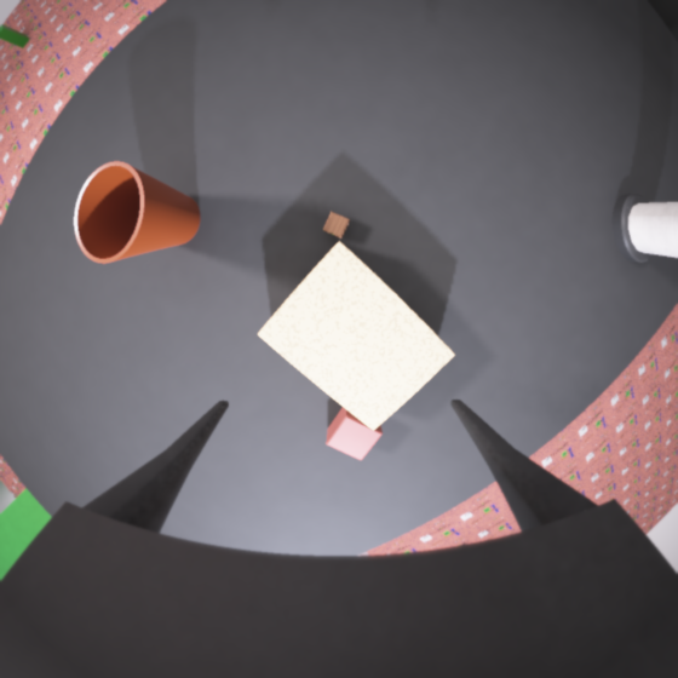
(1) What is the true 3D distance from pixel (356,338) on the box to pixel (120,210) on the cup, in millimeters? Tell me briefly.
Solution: Somewhere around 241 mm.
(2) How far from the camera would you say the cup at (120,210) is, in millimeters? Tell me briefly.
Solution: 208 mm or so.
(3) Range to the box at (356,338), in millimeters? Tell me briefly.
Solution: Somewhere near 247 mm.
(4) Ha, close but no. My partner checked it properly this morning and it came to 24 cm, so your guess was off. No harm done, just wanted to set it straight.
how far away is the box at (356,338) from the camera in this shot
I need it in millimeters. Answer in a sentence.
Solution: It's 240 mm.
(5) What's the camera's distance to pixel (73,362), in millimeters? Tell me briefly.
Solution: Depth: 311 mm.
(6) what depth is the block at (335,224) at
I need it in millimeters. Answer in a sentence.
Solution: That's 248 mm.
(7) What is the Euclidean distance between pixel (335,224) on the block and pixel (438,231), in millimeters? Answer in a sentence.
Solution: It comes to 97 mm.
